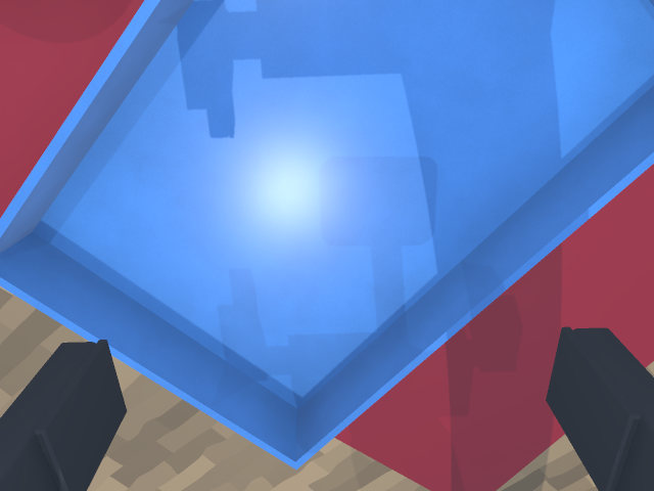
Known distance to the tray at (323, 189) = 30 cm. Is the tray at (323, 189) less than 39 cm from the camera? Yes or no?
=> Yes
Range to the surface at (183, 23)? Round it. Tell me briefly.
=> The surface at (183, 23) has a depth from the camera of 26 cm.
